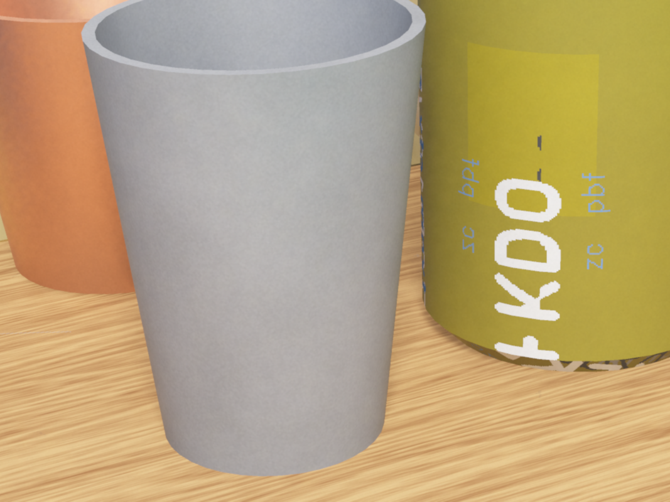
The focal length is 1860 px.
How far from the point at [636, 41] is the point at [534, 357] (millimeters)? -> 86 mm
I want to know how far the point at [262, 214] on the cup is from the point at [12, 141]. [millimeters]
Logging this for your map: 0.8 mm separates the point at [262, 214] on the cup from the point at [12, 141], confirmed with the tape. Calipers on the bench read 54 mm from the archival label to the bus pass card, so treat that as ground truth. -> It looks closer to 138 mm, so I'd double-check that 0.8 mm.
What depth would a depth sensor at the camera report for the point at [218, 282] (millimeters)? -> 408 mm
